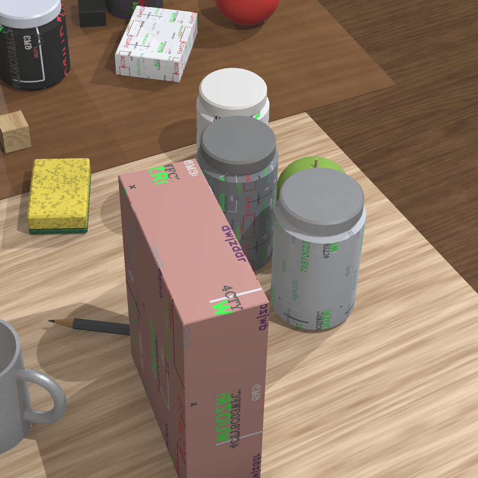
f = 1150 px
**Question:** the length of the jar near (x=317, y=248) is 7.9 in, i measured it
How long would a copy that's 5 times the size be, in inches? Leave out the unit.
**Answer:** 39.5

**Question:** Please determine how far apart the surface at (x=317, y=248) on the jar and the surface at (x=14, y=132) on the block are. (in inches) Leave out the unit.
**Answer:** 21.2

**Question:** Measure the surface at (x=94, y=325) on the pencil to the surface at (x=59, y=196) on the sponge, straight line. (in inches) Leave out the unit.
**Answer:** 8.6

